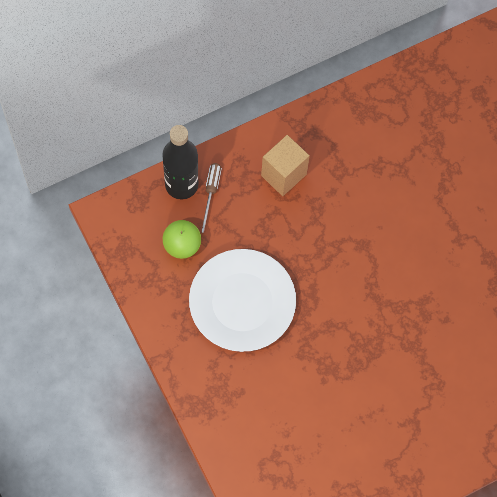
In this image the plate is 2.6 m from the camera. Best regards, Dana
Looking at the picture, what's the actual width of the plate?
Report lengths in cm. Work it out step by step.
Distance from the camera ≈ 260.0 cm (as stated)
Opposite edges: (195, 276), (289, 323)
Span in pixels = √((289 - 195)² + (323 - 276)²) = 105 px
Focal length ≈ 1510 px
Physical span = distance from the camera × span in pixels / focal length = 260.0 × 105 / 1510 = 18.1 cm
